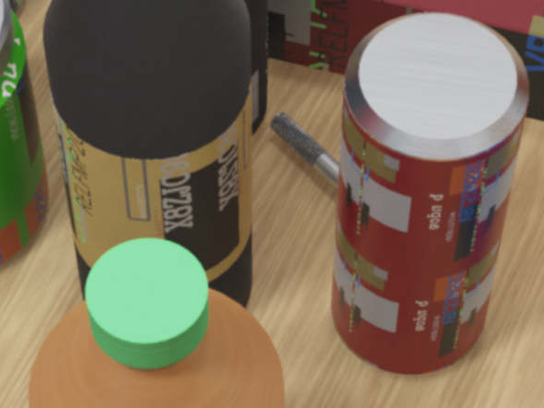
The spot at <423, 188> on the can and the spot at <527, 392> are 123 mm apart.
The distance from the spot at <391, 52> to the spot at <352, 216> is 57 mm.
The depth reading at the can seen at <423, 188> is 544 mm.
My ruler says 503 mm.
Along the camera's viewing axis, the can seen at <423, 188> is 503 mm out.
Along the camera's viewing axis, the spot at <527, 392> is 589 mm out.
